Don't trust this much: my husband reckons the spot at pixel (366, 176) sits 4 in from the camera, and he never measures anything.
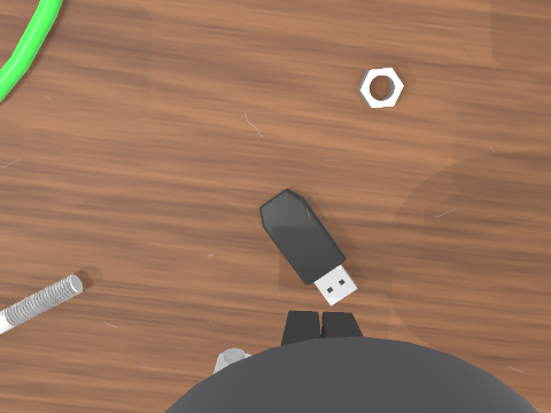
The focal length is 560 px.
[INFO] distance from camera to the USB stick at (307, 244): 8 in
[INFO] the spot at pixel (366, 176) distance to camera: 8 in
